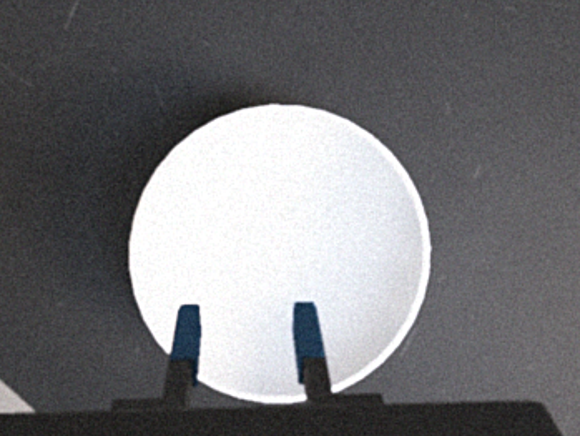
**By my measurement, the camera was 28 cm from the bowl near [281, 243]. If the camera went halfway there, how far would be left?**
14 cm

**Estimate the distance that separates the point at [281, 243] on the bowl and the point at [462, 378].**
Approx. 14 cm

